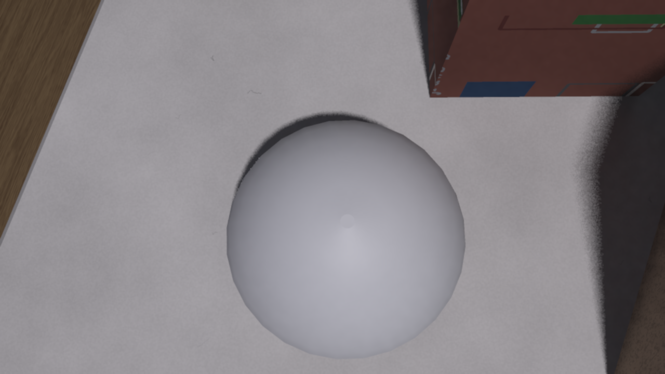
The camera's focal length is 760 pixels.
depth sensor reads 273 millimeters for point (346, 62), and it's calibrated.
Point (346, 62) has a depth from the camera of 273 millimeters.
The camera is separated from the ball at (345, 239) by 191 millimeters.
